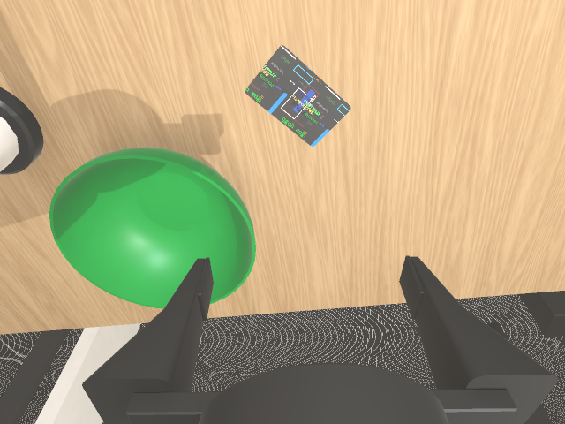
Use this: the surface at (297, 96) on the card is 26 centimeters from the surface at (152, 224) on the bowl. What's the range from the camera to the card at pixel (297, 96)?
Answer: around 40.3 centimeters
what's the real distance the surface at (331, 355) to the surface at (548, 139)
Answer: around 236.3 centimeters
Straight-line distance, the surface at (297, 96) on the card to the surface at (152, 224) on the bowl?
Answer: 26 centimeters
